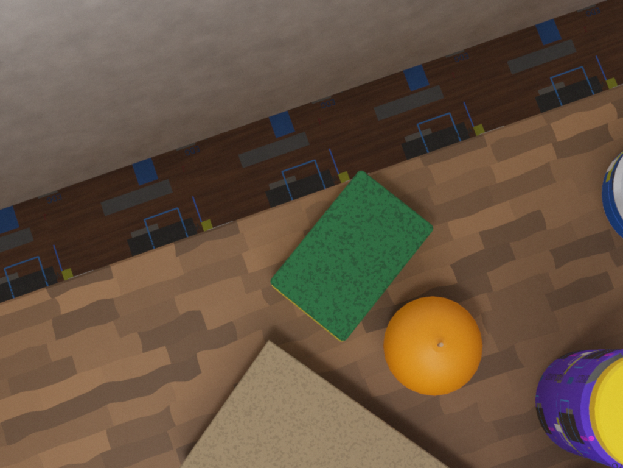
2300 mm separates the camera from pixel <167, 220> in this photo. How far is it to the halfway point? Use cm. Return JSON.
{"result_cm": 115}
